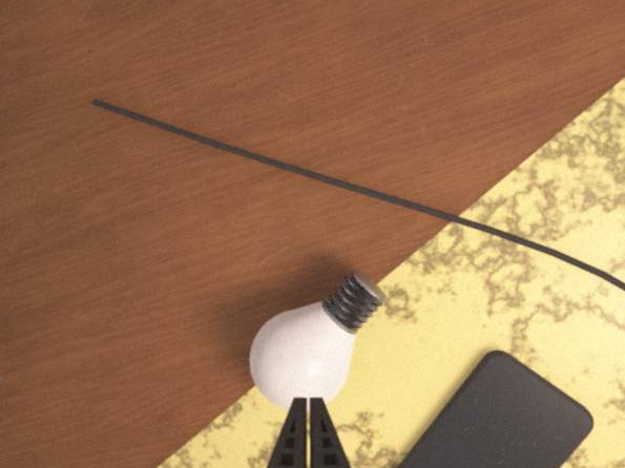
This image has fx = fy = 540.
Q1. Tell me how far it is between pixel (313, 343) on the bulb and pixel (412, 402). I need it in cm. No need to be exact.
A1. 8 cm.

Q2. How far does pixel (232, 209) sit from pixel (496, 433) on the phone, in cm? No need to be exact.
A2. 20 cm.

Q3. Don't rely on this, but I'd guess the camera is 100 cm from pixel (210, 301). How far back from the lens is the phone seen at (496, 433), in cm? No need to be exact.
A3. 31 cm.

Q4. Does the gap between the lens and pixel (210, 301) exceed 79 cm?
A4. No.

